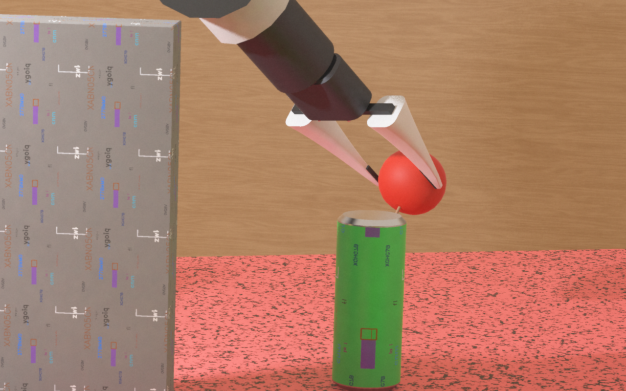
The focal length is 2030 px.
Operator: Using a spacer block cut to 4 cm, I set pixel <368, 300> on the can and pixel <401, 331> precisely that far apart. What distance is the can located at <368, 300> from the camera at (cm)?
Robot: 141 cm.
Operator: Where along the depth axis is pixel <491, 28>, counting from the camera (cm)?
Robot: 361 cm.
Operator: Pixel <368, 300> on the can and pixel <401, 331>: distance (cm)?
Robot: 4 cm.
